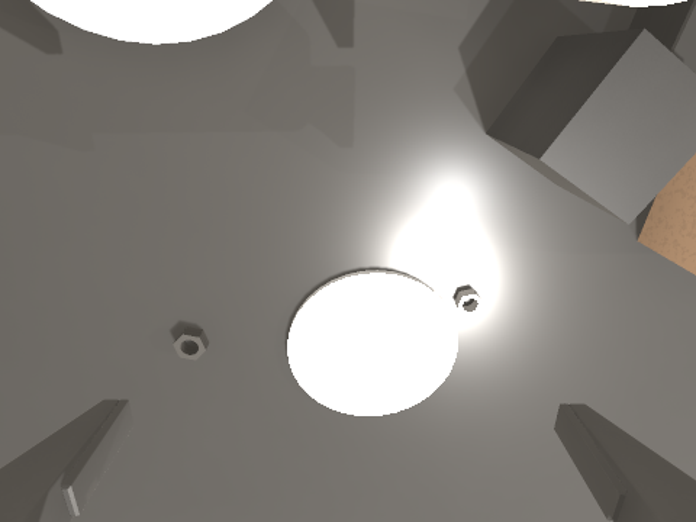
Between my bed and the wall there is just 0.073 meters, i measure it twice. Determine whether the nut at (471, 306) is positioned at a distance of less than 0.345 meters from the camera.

yes

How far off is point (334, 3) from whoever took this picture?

0.197 meters

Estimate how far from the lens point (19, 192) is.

0.224 meters

